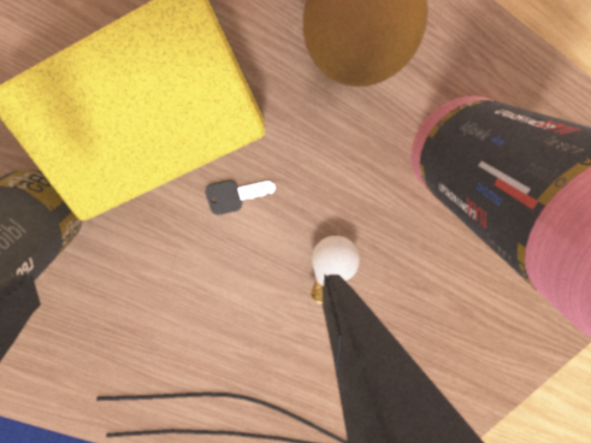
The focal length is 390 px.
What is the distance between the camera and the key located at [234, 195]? Around 24.4 centimeters
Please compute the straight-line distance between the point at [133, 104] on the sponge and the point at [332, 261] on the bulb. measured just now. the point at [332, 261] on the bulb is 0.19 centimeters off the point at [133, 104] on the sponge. Roughly 14.1 centimeters. The 0.19 centimeters figure must have the wrong number or unit.
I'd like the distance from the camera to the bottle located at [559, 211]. Around 12.7 centimeters
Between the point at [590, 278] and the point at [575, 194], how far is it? Around 2.7 centimeters
